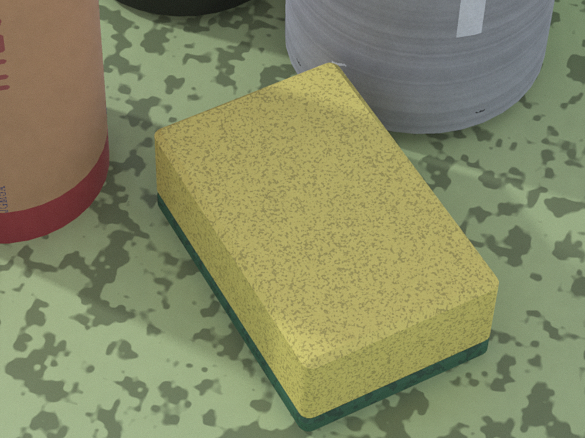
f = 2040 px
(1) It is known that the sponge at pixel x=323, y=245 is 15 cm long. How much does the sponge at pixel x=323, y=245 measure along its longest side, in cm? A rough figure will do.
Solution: 15 cm
